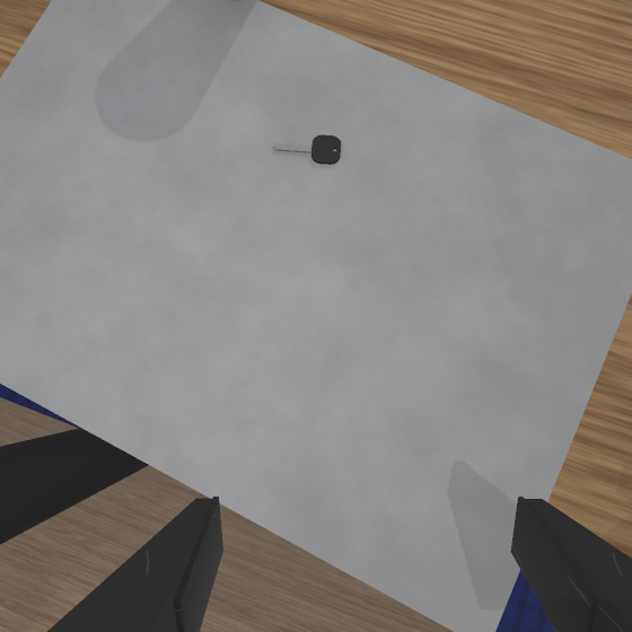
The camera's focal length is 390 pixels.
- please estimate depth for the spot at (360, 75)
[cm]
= 33.9
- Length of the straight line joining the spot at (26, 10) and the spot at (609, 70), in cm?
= 51.6
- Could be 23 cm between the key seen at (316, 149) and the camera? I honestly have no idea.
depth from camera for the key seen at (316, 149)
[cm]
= 32.7
